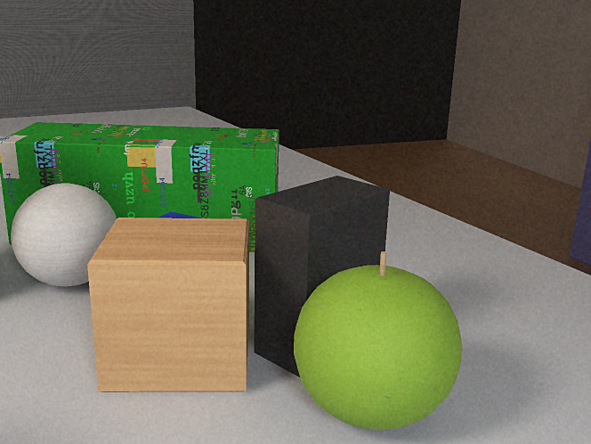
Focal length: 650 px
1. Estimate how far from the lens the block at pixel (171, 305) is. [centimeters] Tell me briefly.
It's 29.3 cm away.
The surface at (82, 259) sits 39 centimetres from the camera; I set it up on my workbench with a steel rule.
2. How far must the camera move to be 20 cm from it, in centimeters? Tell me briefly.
That comes to 19 cm.
